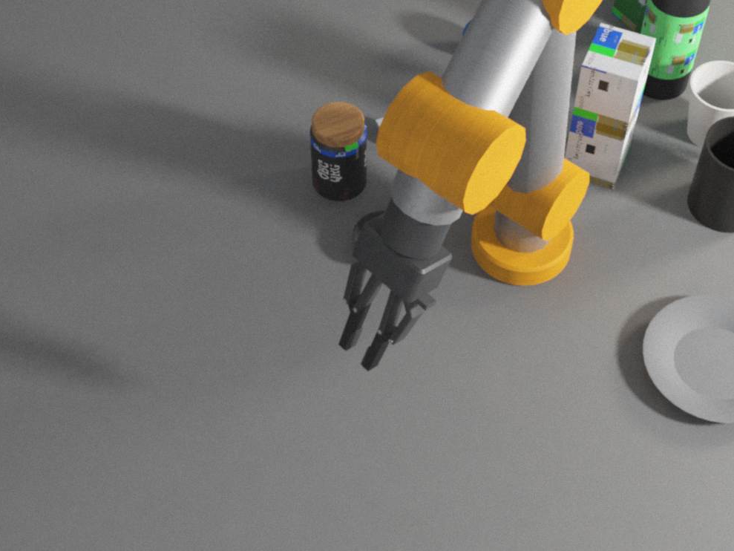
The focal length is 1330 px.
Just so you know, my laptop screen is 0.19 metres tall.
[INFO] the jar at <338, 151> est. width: 0.07 metres.
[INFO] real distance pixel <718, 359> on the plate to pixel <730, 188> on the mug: 0.21 metres.
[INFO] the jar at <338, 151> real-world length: 0.13 metres.
